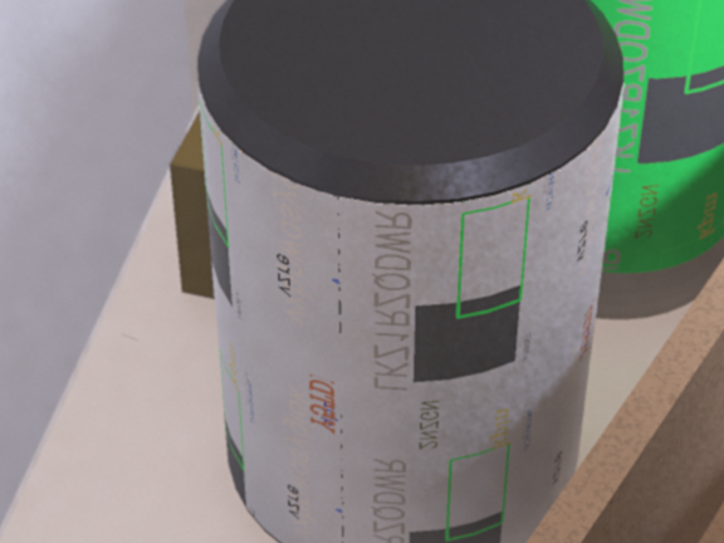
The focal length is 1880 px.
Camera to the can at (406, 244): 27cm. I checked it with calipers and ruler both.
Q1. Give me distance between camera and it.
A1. The depth is 27cm.

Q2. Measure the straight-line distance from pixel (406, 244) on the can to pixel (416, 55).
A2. Straight line: 3cm.

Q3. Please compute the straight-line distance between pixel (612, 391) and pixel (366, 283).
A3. Straight line: 10cm.

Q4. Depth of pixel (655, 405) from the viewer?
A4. 27cm from the camera.

